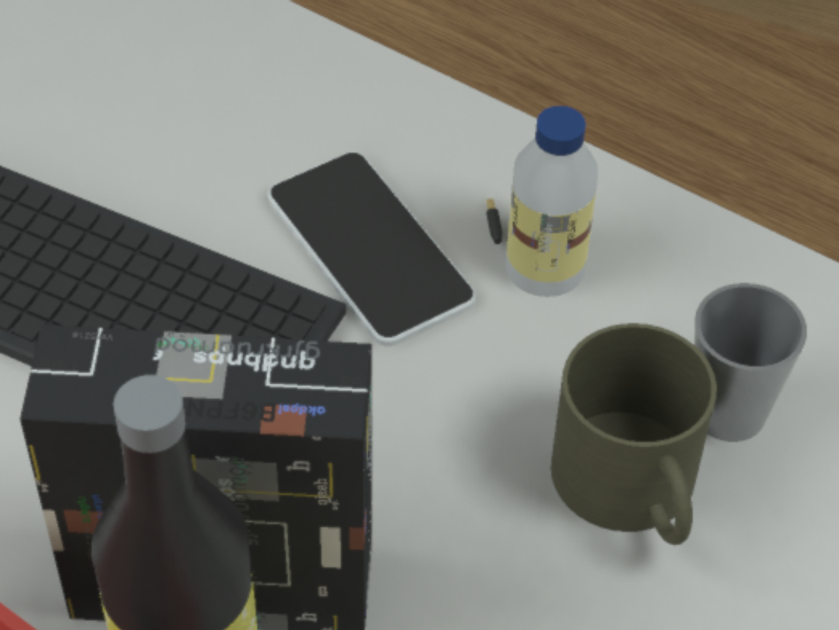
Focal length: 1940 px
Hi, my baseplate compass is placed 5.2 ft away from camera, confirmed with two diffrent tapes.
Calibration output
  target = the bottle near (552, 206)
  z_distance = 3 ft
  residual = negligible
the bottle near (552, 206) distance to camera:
3 ft
